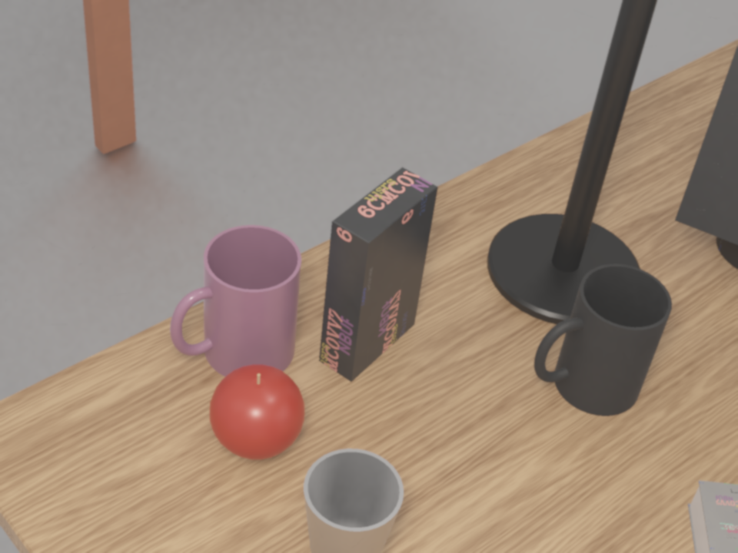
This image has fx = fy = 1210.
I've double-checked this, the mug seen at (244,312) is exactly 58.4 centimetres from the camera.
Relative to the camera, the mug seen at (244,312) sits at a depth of 58.4 centimetres.
